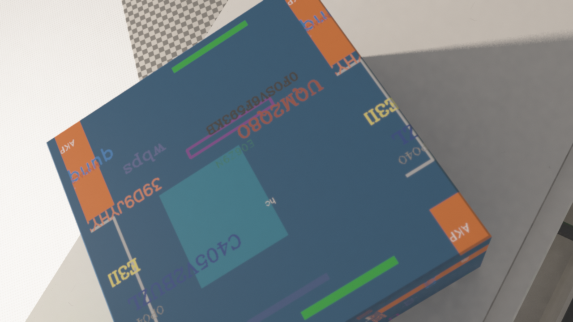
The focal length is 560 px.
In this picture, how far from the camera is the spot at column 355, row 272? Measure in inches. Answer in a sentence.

The distance between the lens and the spot at column 355, row 272 is 7.6 in.

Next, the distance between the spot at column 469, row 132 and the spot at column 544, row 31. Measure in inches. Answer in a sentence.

A string stretched from the spot at column 469, row 132 to the spot at column 544, row 31 would measure 2.6 in.

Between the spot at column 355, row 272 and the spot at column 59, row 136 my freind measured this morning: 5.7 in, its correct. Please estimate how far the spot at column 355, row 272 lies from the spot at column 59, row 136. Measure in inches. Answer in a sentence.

From the spot at column 355, row 272 to the spot at column 59, row 136 it is 5.7 in.

